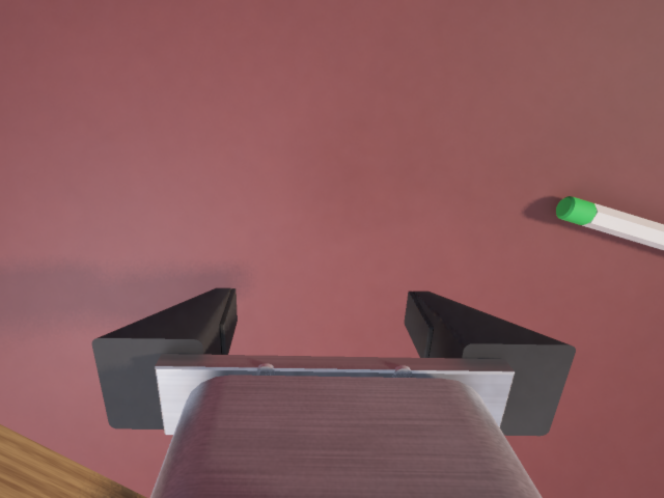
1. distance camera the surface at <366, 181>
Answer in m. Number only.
0.184
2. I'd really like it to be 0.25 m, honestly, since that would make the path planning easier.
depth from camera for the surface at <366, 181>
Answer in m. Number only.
0.184
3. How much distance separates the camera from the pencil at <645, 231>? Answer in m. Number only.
0.188
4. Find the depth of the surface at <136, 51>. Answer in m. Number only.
0.159
